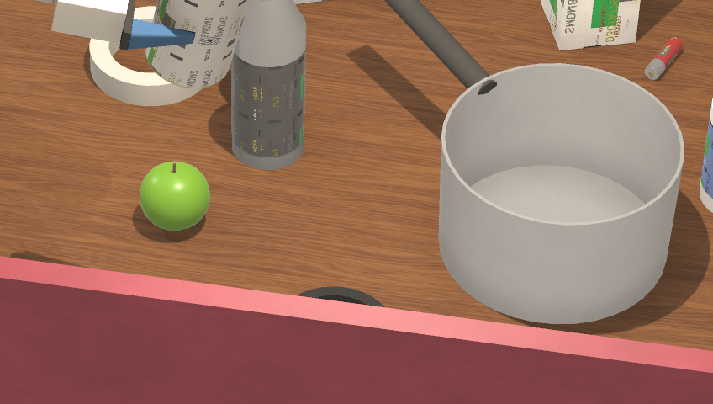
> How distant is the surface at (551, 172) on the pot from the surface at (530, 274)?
Between the surface at (551, 172) on the pot and the surface at (530, 274), the distance is 19 centimeters.
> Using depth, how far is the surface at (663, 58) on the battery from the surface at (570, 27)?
Straight-line distance, the surface at (663, 58) on the battery to the surface at (570, 27): 9 centimeters.
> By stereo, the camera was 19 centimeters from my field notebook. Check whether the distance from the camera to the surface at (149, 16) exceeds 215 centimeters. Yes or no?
Yes.
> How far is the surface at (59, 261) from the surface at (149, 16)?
The 3D distance between the surface at (59, 261) and the surface at (149, 16) comes to 30 centimeters.
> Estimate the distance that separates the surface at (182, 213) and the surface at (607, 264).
In the real scene, the surface at (182, 213) and the surface at (607, 264) are separated by 36 centimeters, point to point.
